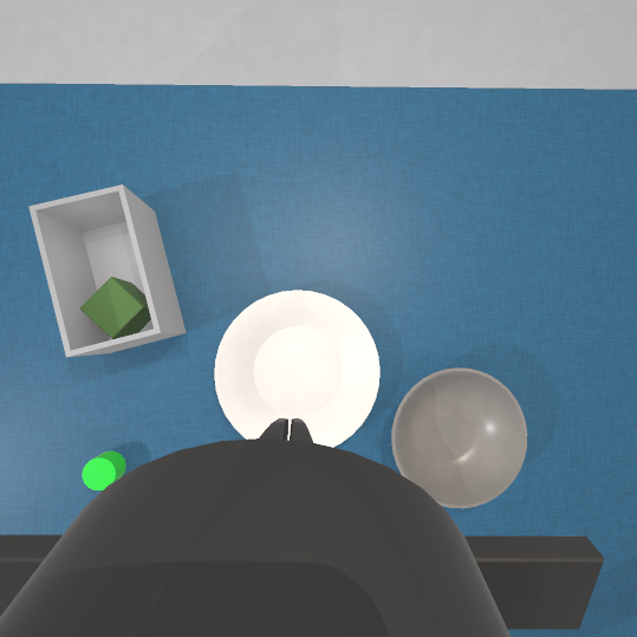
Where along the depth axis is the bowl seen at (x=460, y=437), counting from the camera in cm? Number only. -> 37
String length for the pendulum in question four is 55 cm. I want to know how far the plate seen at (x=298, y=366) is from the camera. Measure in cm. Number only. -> 37
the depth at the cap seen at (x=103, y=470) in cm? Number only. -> 34
